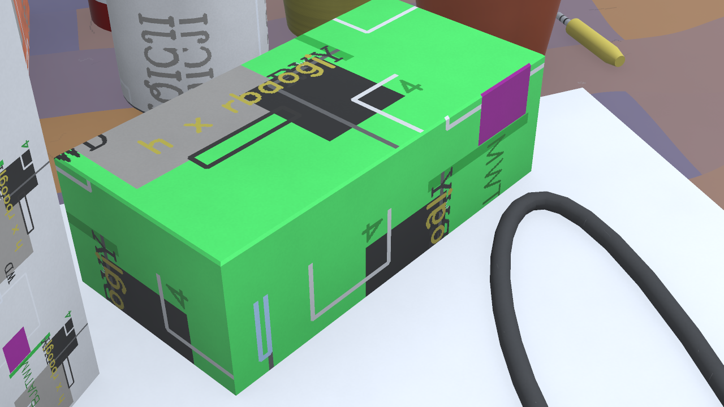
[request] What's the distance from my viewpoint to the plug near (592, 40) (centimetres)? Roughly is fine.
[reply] 46 cm
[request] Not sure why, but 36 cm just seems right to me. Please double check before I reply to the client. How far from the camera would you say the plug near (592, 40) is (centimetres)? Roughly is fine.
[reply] 46 cm
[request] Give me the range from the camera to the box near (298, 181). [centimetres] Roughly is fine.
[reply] 29 cm
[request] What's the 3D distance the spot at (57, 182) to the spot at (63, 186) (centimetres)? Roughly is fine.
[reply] 8 cm
